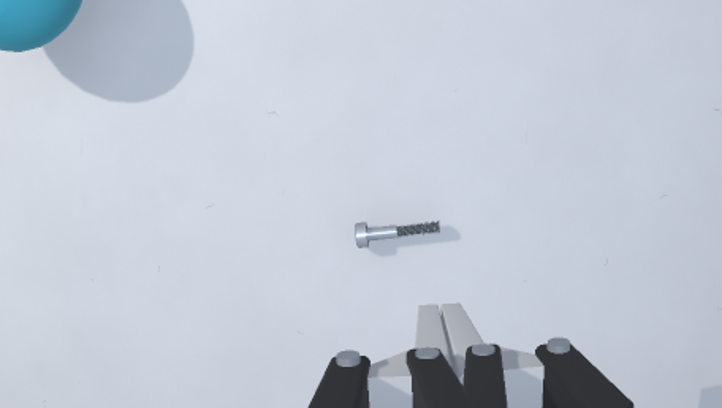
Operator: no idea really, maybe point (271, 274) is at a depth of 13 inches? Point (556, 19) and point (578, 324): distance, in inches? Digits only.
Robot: 5.8
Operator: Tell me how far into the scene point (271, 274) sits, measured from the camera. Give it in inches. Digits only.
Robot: 10.3
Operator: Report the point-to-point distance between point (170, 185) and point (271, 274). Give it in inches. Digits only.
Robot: 2.6
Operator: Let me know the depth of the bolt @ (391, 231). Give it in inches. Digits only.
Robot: 9.7
